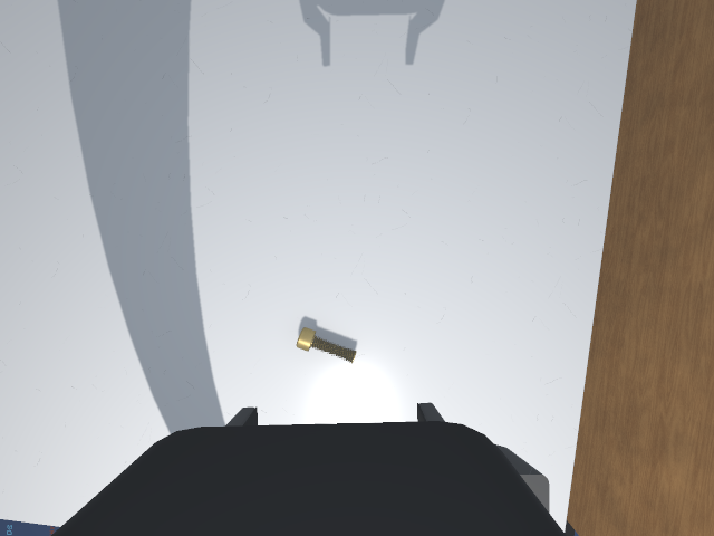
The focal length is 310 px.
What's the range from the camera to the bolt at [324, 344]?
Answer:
44 centimeters
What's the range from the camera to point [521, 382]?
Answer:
45.6 centimeters
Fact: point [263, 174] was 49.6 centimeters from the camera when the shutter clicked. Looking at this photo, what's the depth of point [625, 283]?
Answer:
59.7 centimeters
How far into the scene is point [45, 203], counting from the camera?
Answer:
50.4 centimeters
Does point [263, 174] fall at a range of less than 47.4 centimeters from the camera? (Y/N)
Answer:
N
